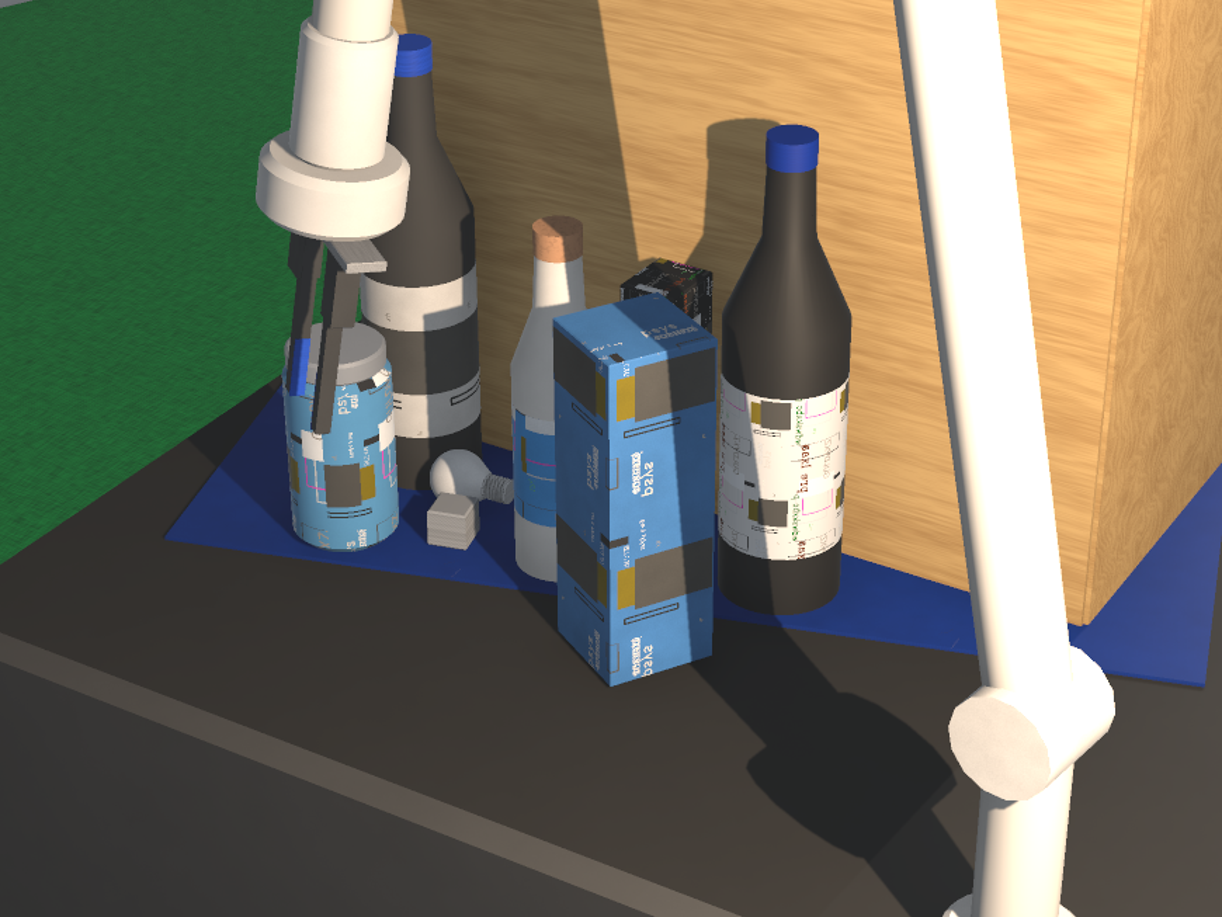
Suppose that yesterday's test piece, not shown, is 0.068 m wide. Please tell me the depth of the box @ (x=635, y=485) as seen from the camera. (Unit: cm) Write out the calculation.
Physical size ≈ 22.6 cm
Edges: (635, 298), (635, 678)
Size in the image = 678 - 298 = 380 px
Focal length ≈ 2620 px
Distance from the camera = focal length × physical size / size in the image = 2620 × 22.6 / 380 = 155.8 cm
